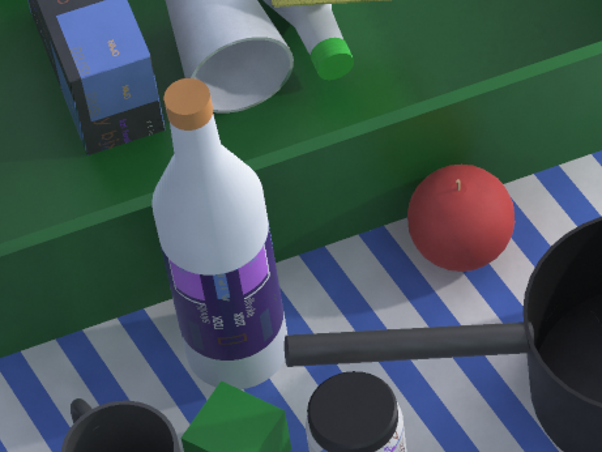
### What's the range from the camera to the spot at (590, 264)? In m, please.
It's 2 m away.

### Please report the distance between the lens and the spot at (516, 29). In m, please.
Close to 2.2 m.

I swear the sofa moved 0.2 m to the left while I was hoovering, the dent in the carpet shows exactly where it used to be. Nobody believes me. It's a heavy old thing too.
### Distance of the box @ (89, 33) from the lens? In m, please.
Close to 2.1 m.

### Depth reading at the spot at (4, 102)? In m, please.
Approximately 2.2 m.

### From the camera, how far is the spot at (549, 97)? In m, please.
The spot at (549, 97) sits about 2.1 m away.

